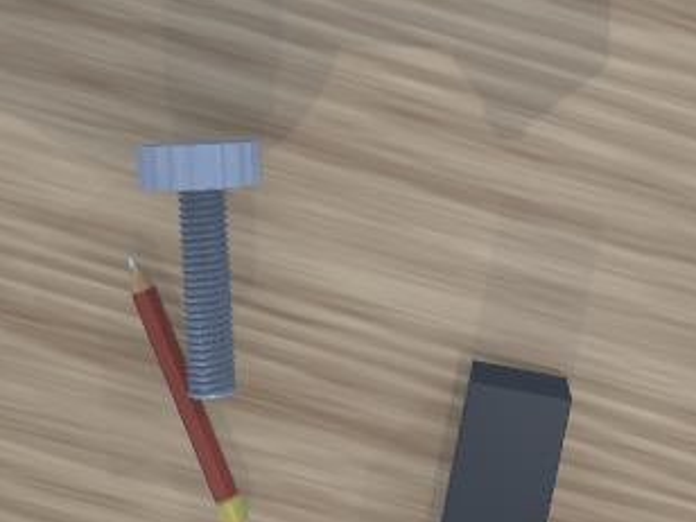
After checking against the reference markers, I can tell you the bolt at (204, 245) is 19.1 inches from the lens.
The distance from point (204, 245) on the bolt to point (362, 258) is 3 inches.
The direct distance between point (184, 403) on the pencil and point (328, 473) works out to 3 inches.
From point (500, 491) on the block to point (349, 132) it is 7 inches.
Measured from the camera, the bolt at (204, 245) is 19.1 inches away.
